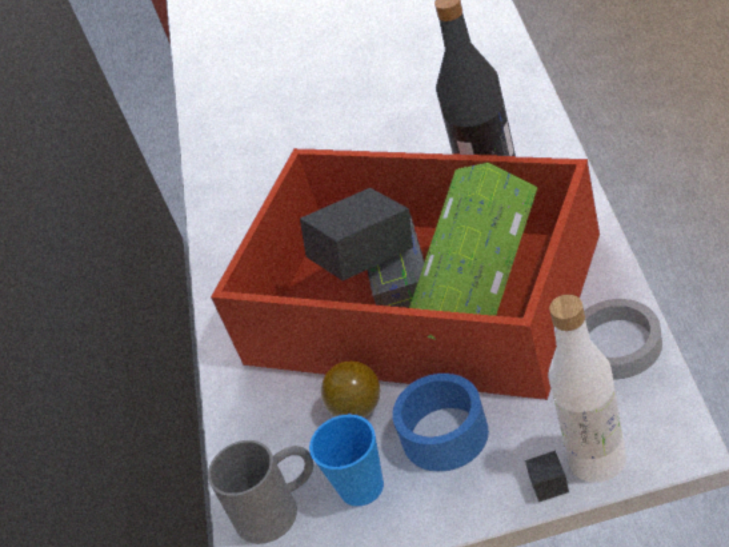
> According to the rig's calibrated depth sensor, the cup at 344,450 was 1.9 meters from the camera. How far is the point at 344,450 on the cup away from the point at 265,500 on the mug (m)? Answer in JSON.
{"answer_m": 0.15}
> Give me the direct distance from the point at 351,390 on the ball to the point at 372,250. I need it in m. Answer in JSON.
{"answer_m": 0.23}
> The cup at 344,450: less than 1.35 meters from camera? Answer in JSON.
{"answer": false}
